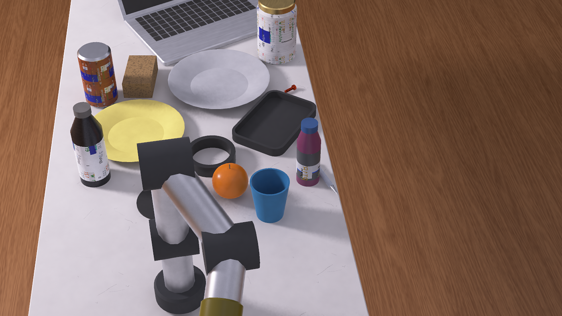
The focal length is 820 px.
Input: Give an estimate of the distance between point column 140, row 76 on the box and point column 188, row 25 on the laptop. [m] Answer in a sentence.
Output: The distance from point column 140, row 76 on the box to point column 188, row 25 on the laptop is 0.25 m.
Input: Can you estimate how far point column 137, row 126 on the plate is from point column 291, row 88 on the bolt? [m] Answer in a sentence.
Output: Between point column 291, row 88 on the bolt and point column 137, row 126 on the plate, the distance is 0.33 m.
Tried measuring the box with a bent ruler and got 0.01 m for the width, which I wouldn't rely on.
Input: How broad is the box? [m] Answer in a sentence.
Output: In reality, the box is 0.07 m wide.
